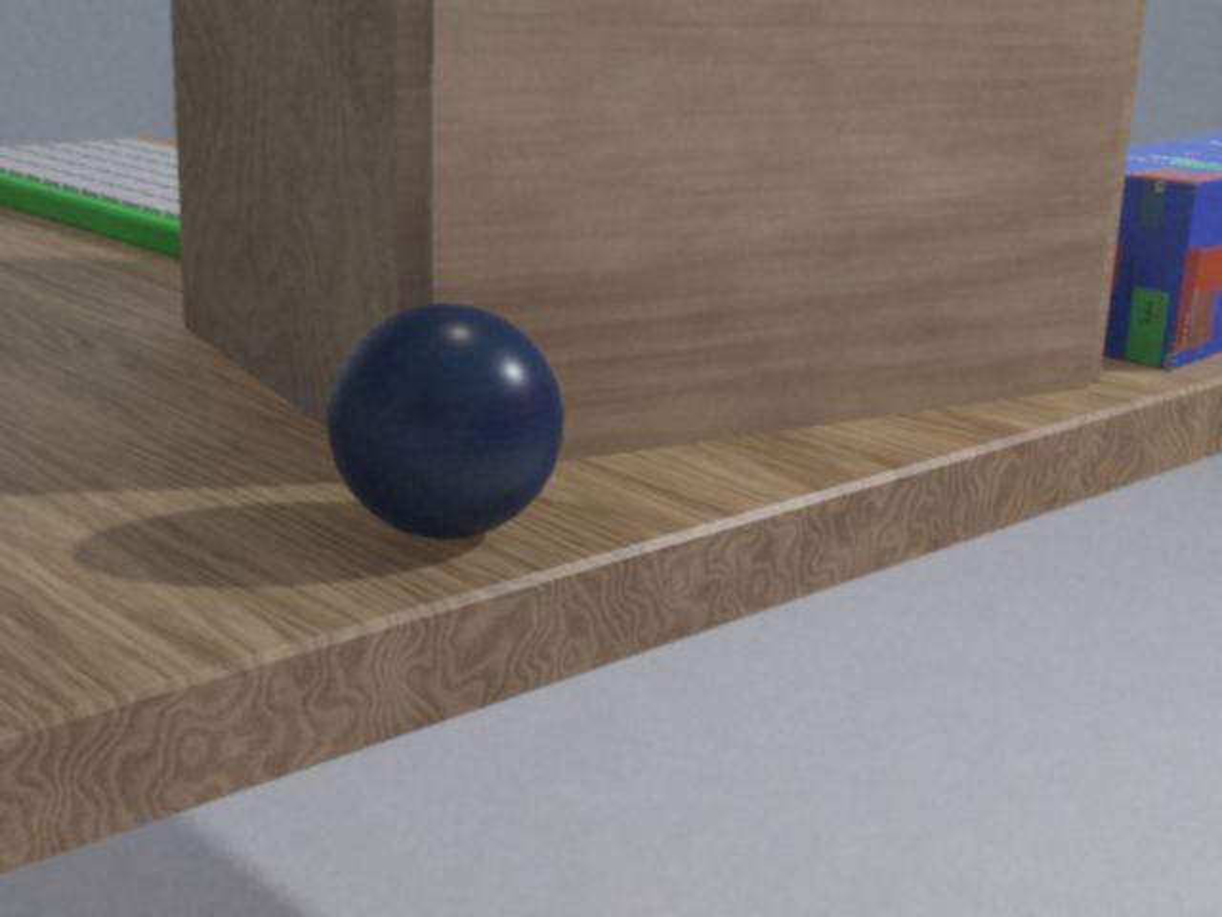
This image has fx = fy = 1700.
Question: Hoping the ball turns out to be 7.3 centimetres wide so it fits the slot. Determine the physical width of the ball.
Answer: 5.4 centimetres.

